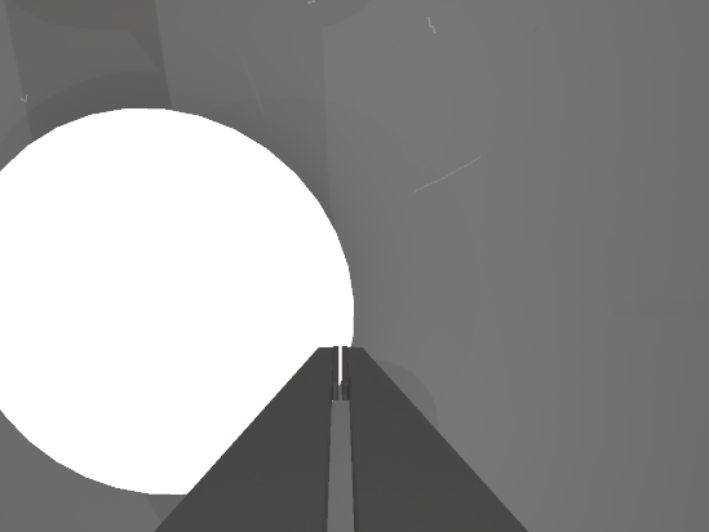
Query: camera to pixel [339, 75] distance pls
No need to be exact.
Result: 0.18 m from the camera.
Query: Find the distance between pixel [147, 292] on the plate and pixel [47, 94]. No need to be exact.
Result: They're about 0.08 m apart.
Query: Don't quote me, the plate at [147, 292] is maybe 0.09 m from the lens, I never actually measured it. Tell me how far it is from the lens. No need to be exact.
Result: The camera is 0.19 m from the plate at [147, 292].
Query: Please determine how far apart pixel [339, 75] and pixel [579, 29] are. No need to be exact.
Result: They're about 0.09 m apart.
